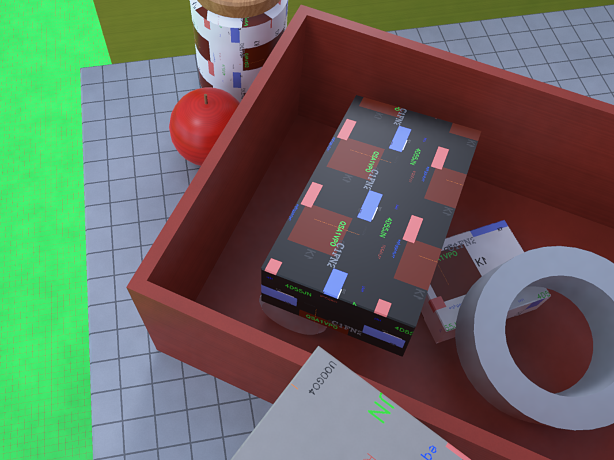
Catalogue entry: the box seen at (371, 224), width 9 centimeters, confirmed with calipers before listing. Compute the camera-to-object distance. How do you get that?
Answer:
True size ≈ 9.0 cm (from the question)
Opposite edges: (301, 196), (443, 244)
Apparent size = sqrt((443 - 301)^2 + (244 - 196)^2) = 150 px
Focal length ≈ 590 px
Distance from the camera = focal length * true size / apparent size = 590 * 9.0 / 150 = 35.4 cm
